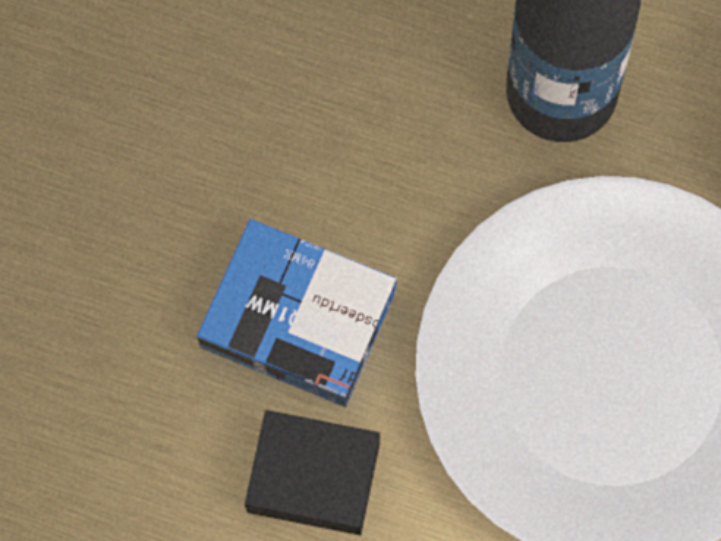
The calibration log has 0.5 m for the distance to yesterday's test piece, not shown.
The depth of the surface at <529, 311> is 1.37 m.
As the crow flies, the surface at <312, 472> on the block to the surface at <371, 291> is 0.1 m.
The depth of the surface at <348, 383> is 1.34 m.
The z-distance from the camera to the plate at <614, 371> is 1.36 m.
